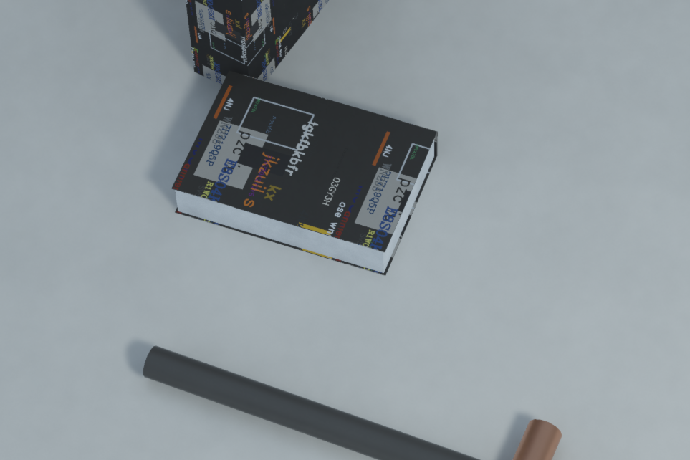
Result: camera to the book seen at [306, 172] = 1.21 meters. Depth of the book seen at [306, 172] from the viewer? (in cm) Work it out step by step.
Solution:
Depth ≈ 121.0 cm (from the question)
No estimate is needed, so the answer is 121.0 cm.
